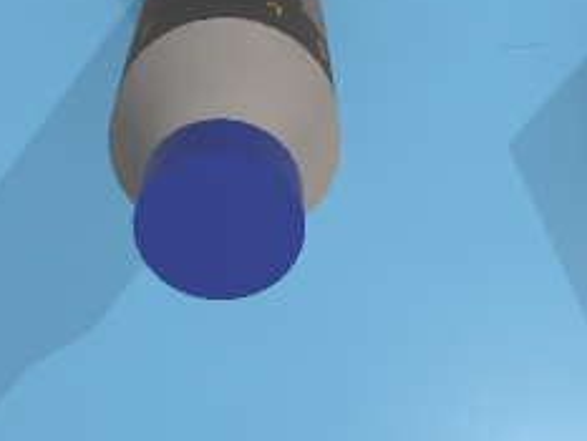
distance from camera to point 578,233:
12.5 inches
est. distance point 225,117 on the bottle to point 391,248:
5.1 inches
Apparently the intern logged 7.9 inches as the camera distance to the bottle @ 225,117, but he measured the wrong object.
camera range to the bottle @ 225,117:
7.8 inches
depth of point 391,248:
12.5 inches
